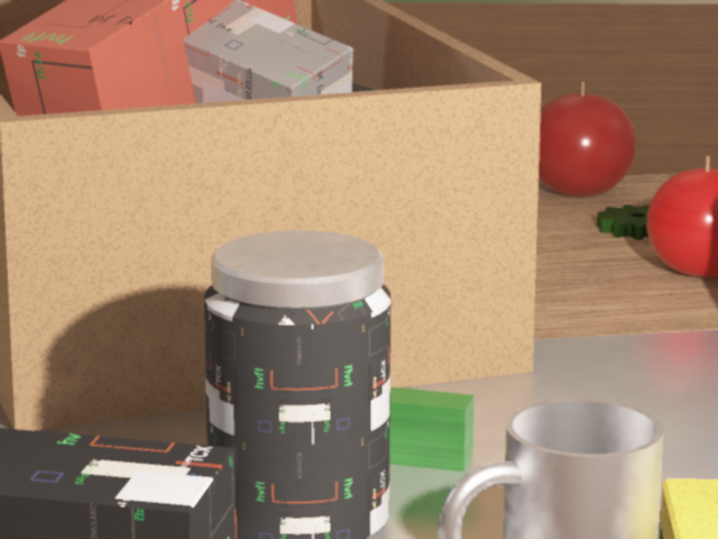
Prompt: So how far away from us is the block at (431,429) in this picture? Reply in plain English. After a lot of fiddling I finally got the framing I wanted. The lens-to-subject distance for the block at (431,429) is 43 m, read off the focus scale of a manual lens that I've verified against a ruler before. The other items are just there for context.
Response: I think there's been a mix-up: it looks like 43.1 inches, not 43 m.

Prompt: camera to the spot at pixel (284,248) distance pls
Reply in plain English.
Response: 39.5 inches from the camera.

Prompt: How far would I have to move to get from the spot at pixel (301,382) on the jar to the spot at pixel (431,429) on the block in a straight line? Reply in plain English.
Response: roughly 5.7 inches

